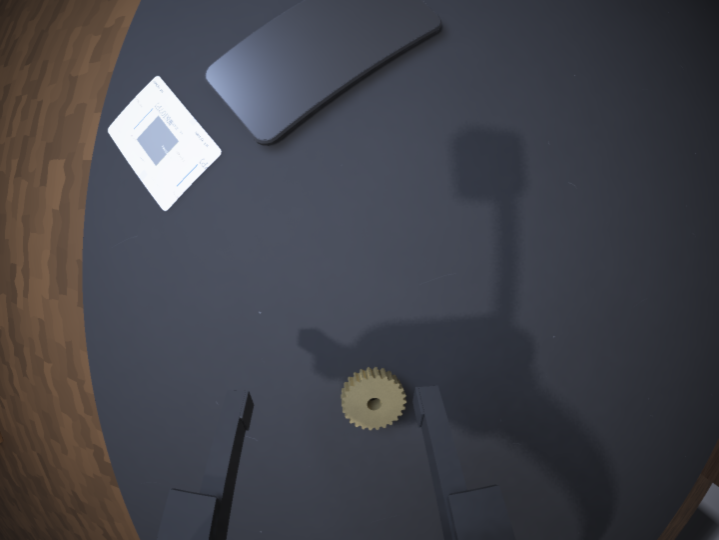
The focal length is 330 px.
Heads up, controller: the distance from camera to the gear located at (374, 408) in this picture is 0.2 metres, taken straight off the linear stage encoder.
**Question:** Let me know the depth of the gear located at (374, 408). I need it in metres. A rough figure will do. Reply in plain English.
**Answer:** 0.2 metres from the camera.

